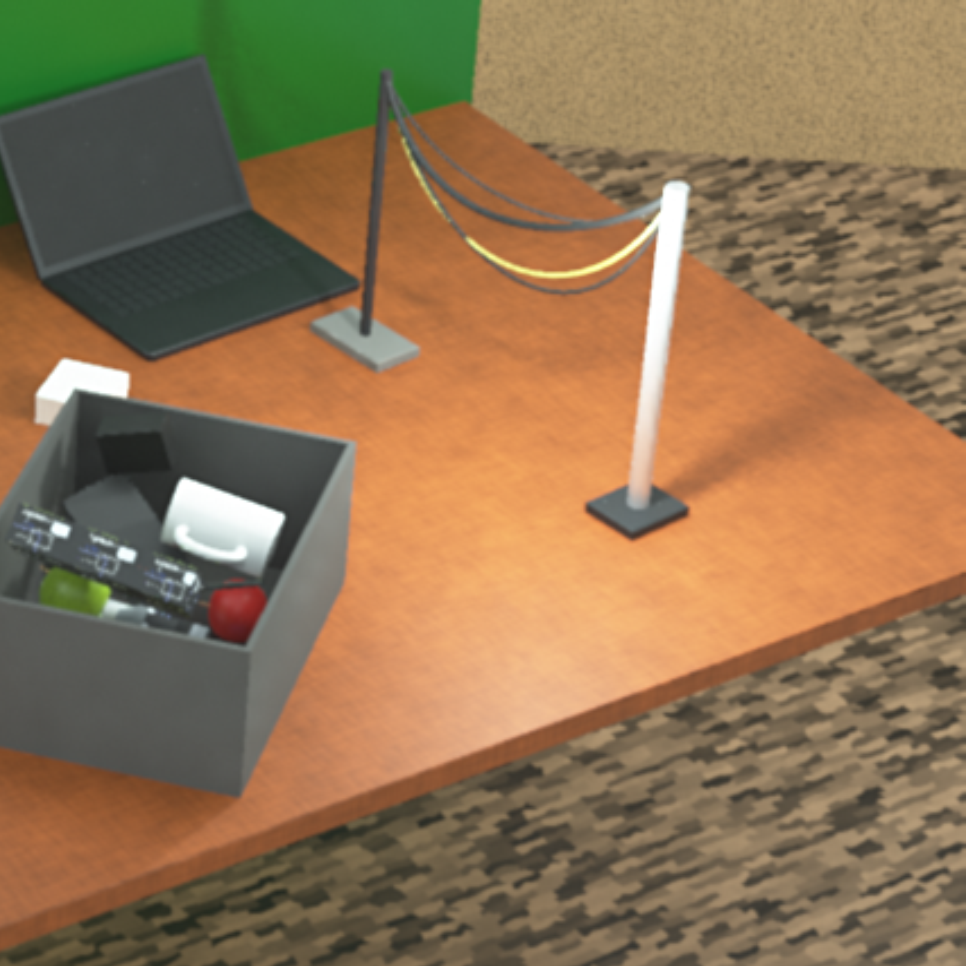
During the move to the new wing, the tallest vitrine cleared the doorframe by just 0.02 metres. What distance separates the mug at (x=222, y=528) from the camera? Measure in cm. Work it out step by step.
Actual span ≈ 6.3 cm
Edge pixels: (211, 557), (233, 498)
Span in pixels = √((233 - 211)² + (557 - 498)²) = 63 px
Focal length ≈ 4290 px
Depth = focal length · actual span / span in pixels = 4290 · 6.3 / 63 = 429.0 cm
